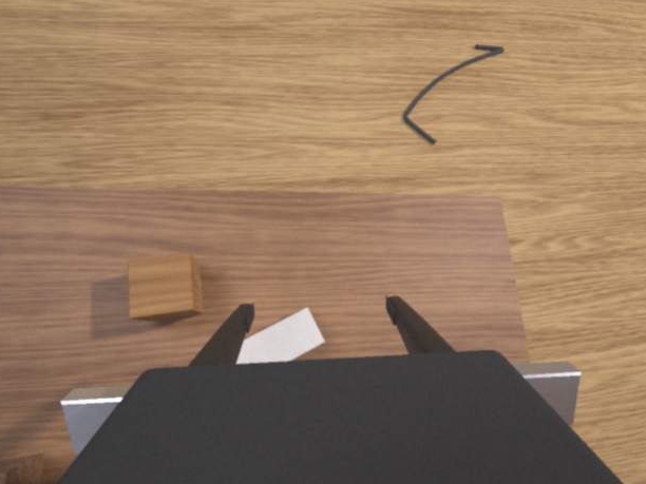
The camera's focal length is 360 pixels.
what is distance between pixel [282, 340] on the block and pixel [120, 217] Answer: 6 inches
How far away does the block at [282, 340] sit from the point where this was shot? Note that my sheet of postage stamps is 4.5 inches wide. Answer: 9.7 inches
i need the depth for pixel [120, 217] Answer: 10.6 inches
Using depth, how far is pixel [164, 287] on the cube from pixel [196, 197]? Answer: 3.4 inches
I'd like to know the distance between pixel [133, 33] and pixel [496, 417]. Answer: 15.1 inches
